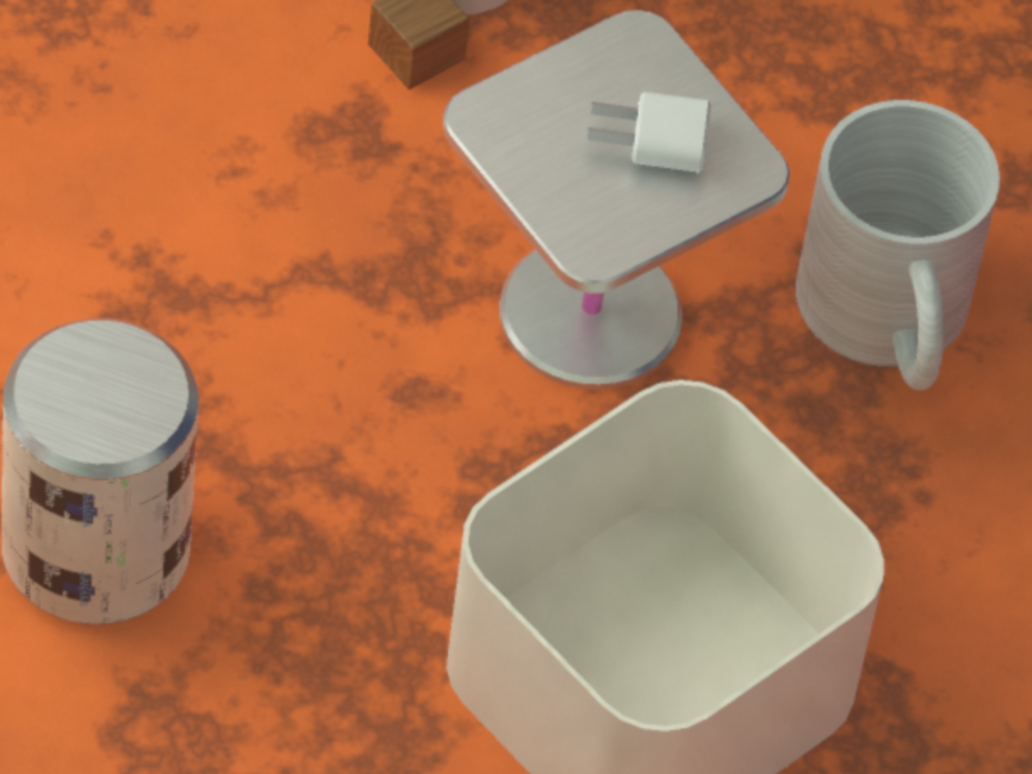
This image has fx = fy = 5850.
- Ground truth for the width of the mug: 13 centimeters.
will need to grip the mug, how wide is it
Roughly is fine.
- 13 centimeters
